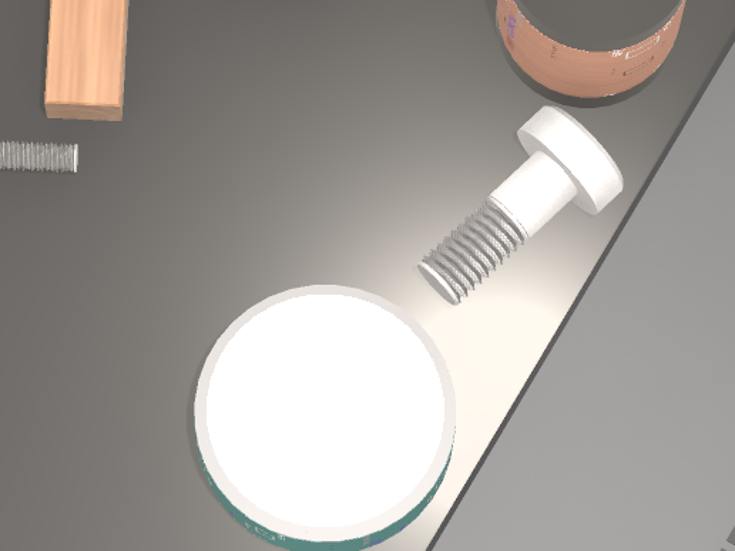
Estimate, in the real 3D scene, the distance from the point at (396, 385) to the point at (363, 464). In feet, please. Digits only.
0.1
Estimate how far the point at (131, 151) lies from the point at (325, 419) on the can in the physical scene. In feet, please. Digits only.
0.4
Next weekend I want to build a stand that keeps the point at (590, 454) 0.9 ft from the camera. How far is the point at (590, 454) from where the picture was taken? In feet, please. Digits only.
6.3
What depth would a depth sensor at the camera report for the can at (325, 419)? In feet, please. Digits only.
6.2
